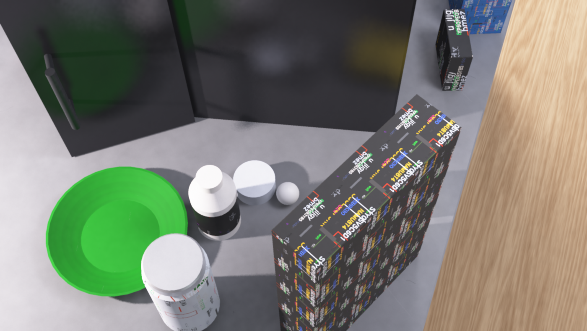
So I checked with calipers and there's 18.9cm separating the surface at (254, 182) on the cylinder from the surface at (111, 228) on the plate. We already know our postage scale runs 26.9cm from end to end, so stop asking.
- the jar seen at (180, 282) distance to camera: 79.1cm
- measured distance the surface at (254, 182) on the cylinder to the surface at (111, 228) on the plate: 18.9cm
